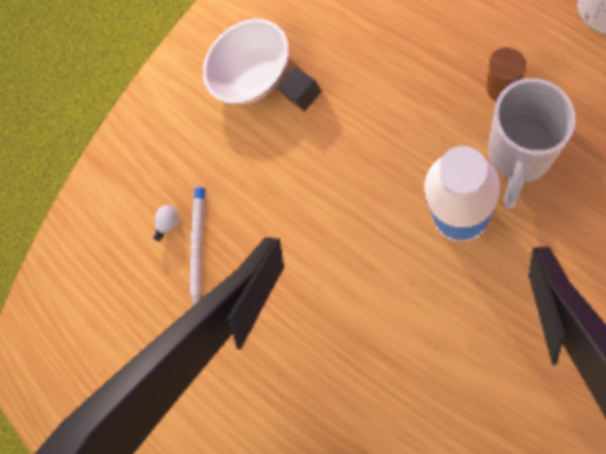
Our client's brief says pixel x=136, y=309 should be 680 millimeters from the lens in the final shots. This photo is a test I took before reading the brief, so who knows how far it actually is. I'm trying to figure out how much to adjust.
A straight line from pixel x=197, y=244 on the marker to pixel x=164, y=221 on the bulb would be 44 millimeters long.
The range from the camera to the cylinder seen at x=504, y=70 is 366 millimeters.
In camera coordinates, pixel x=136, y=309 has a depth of 512 millimeters.
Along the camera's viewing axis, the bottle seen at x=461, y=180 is 265 millimeters out.
